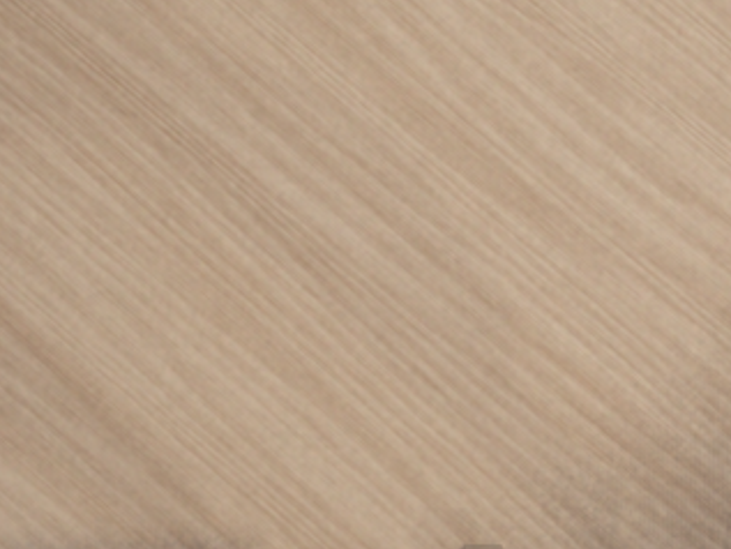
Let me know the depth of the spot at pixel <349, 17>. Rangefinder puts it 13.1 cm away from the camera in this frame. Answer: 13.1 cm.
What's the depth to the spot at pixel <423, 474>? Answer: 11.9 cm.
